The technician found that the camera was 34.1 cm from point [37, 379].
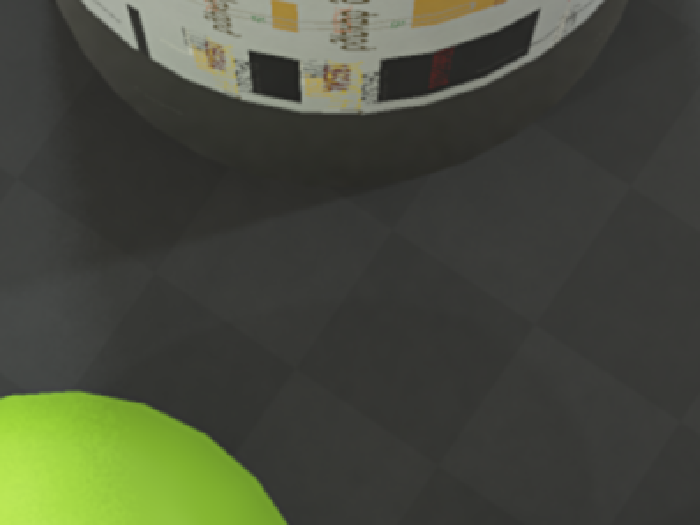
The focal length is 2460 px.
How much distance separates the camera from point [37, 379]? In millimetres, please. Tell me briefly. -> 341 mm from the camera.
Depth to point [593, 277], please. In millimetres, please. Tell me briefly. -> It's 344 mm away.
